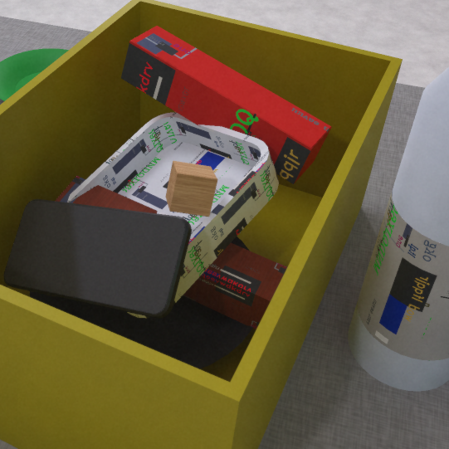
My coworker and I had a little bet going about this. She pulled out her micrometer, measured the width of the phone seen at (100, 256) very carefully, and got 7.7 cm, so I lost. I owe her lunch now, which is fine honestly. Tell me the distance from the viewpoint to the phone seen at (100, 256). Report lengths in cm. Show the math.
Actual span = 7.7 cm (given)
Edges: (86, 303), (107, 207)
Span in pixels = sqrt((107 - 86)**2 + (303 - 207)**2) = 98 px
Focal length ~ 690 px
Distance from the camera = focal length * actual span / span in pixels = 690 * 7.7 / 98 = 54.2 cm
